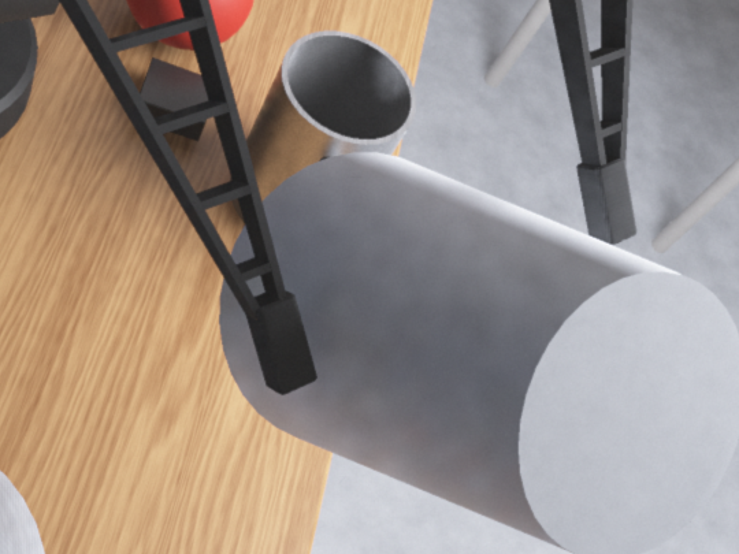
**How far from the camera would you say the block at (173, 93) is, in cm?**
Maybe 67.2 centimeters.

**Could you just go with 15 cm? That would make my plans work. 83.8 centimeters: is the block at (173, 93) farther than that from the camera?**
no

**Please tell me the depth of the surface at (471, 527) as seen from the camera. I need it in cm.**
Around 146.6 centimeters.

